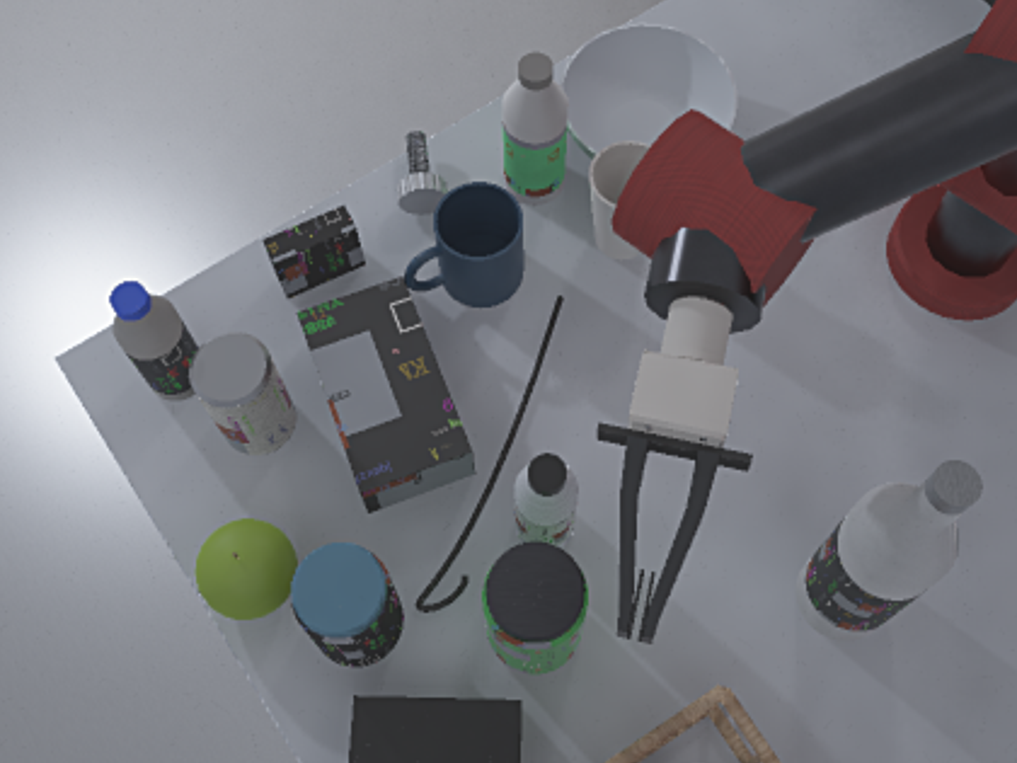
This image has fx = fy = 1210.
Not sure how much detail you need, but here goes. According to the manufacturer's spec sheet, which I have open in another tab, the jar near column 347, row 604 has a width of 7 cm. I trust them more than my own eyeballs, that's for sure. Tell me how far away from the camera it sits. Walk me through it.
Real size = 7.0 cm (your figure)
Edge pixels: (303, 626), (392, 582)
Size in pixels = √((392 - 303)² + (626 - 582)²) = 99 px
Depth = focal length × real size / size in pixels = 1210 × 7.0 / 99 = 85.6 cm
